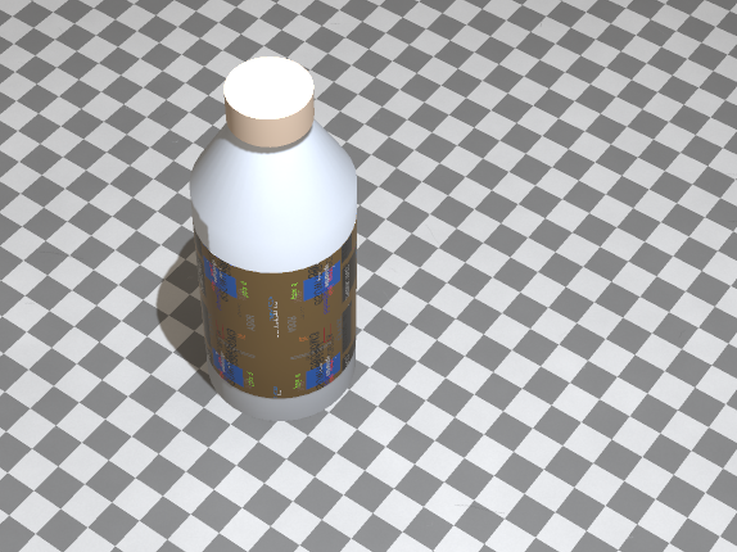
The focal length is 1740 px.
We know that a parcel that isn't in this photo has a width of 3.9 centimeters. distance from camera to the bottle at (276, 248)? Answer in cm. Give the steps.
Physical span ~ 5.8 cm
Opposite edges: (194, 238), (356, 238)
Apparent span = 356 - 194 = 162 px
Depth = focal length * physical span / apparent span = 1740 * 5.8 / 162 = 62.3 cm
